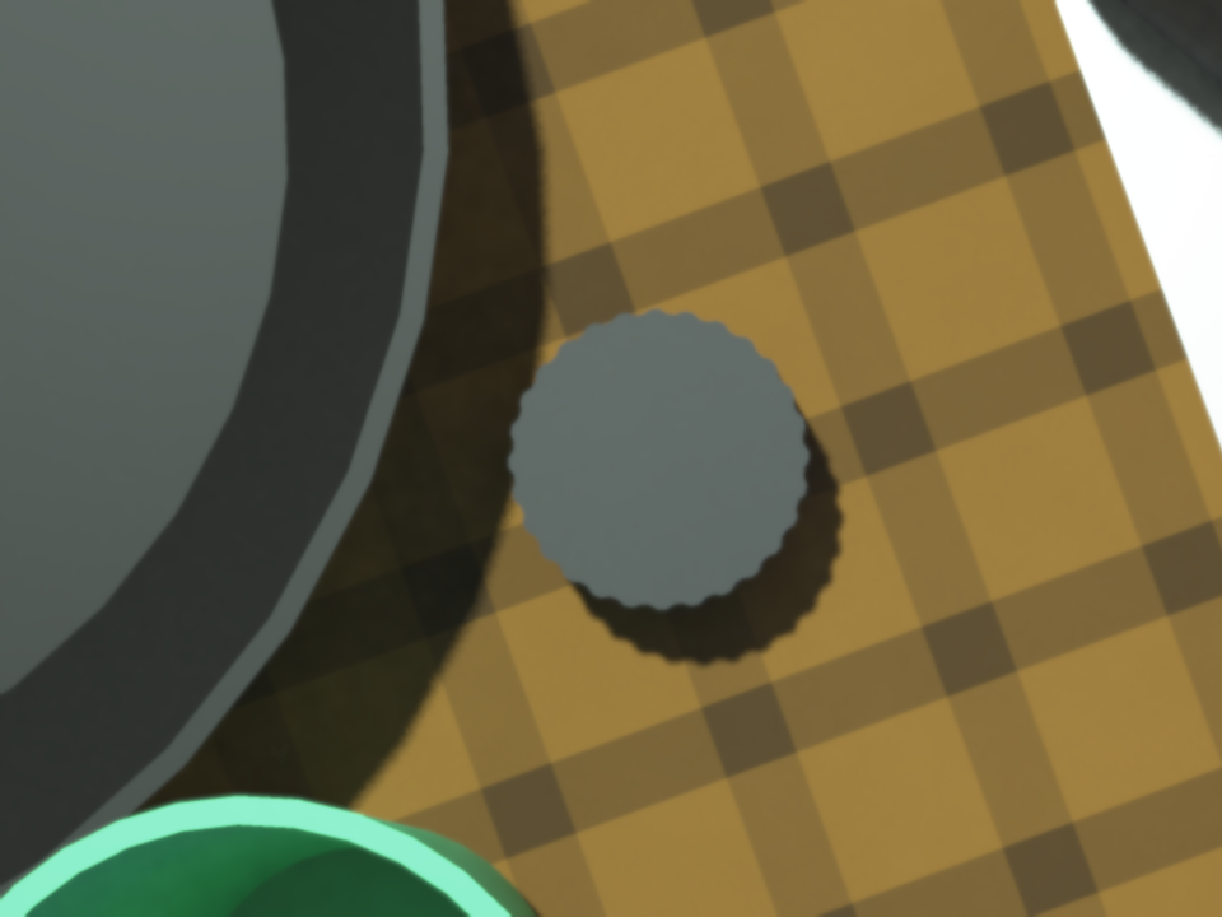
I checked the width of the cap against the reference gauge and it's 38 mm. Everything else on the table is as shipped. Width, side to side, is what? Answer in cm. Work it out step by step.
Real span: about 3.8 cm (as stated)
So the width is 3.8 cm.
